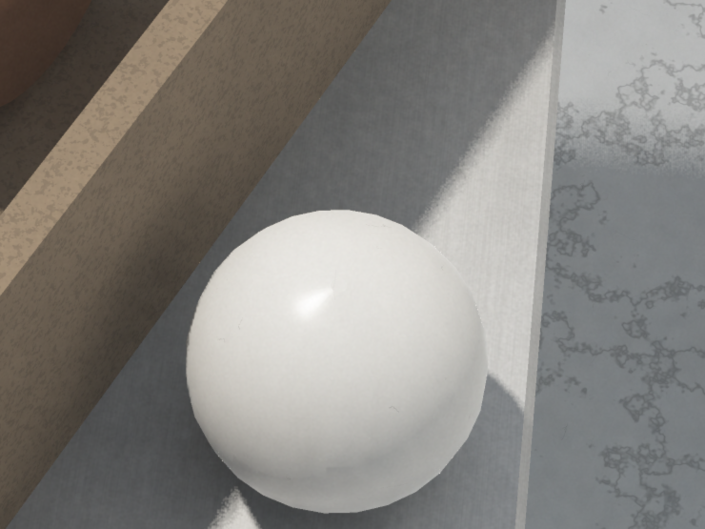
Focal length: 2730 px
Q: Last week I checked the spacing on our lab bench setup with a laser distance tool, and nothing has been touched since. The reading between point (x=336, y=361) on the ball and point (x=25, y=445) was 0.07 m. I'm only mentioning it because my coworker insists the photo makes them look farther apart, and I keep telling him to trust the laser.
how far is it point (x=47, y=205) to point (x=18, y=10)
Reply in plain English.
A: I get 0.08 m.
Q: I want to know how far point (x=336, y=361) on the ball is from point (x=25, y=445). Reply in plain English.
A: Straight line: 0.07 m.
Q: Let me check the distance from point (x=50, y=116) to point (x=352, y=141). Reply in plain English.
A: It comes to 0.07 m.
